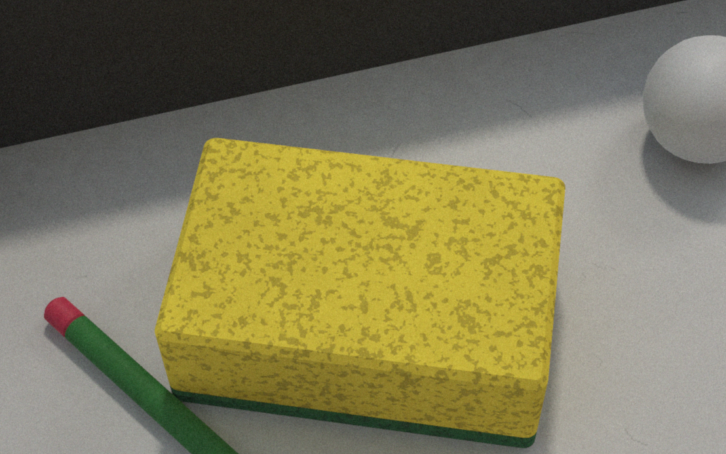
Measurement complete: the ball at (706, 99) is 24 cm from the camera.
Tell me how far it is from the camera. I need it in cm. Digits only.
24

